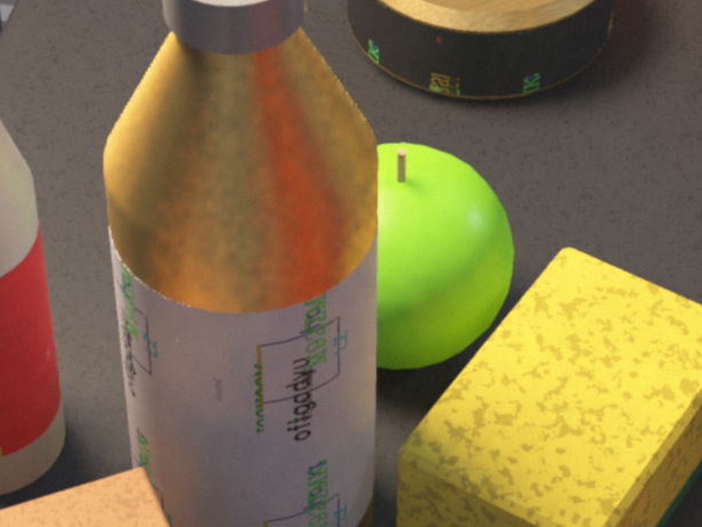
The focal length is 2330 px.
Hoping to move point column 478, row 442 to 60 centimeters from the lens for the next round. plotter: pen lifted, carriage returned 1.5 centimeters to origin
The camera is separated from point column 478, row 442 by 58 centimeters.
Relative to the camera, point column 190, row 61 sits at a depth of 49 centimeters.
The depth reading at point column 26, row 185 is 56 centimeters.
